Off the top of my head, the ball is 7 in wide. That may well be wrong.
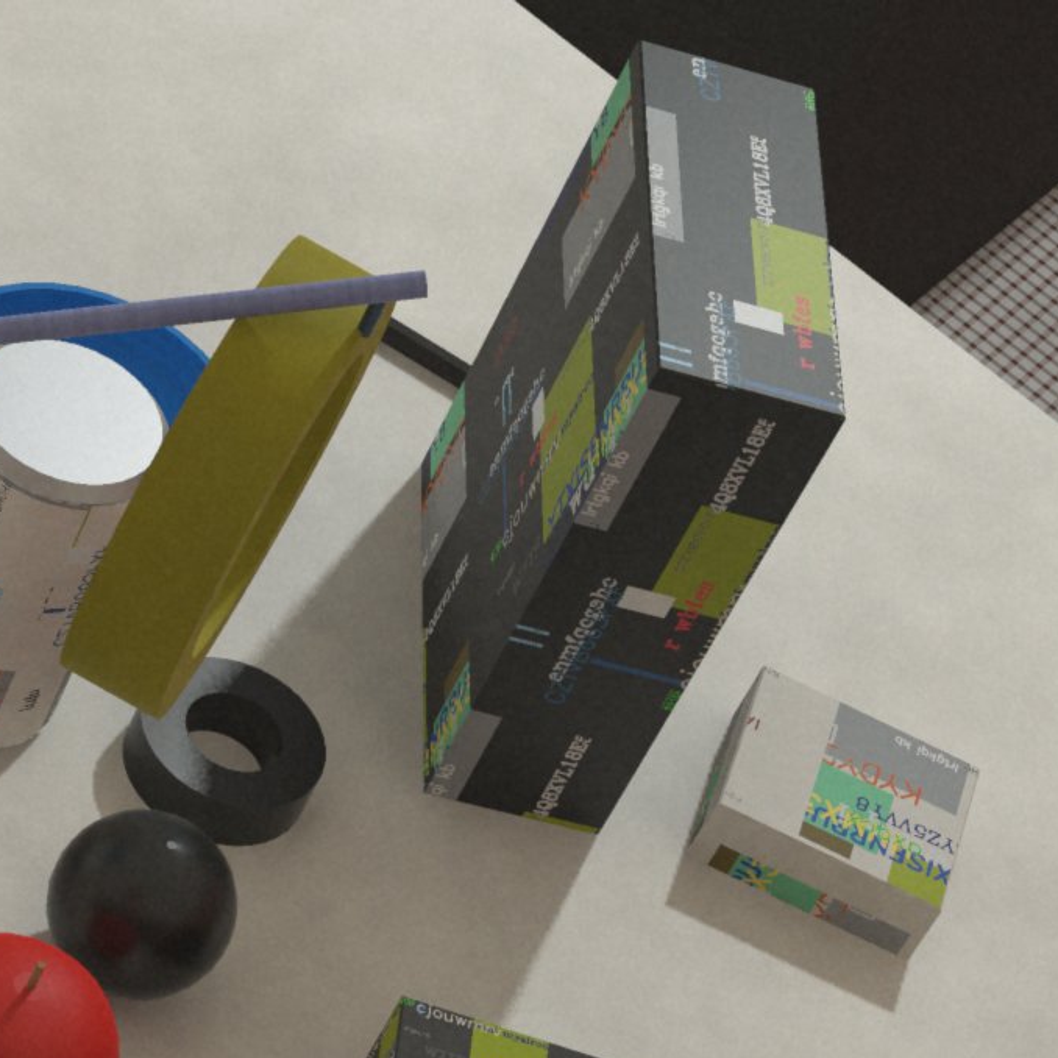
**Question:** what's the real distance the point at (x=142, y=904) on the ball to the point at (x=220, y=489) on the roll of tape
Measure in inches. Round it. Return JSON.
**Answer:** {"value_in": 17}

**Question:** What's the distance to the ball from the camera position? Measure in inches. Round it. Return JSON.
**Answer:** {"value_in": 56}

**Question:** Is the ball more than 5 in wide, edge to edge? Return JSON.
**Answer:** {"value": false}

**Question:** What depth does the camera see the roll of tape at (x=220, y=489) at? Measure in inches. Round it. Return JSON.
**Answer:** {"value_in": 39}

